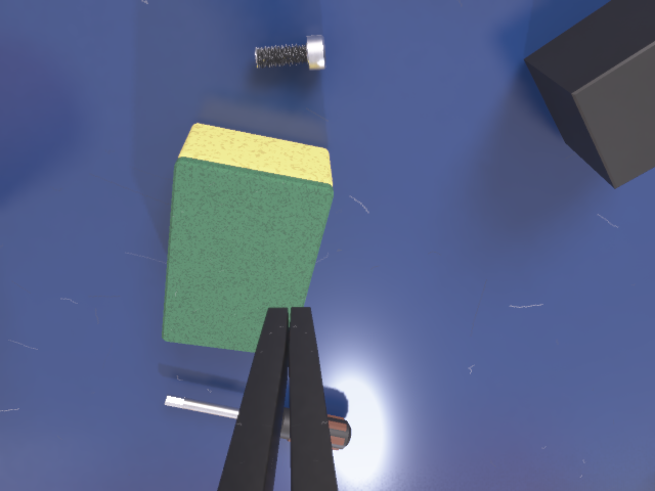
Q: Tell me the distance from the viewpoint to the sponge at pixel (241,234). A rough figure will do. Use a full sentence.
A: The camera sees the sponge at pixel (241,234) at a depth of 20 centimetres.
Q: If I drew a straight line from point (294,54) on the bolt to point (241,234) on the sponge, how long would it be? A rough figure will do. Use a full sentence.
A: A straight line from point (294,54) on the bolt to point (241,234) on the sponge would be 7 centimetres long.
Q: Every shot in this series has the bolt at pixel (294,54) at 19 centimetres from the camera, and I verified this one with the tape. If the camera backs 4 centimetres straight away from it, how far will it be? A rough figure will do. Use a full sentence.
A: It works out to 23 centimetres.
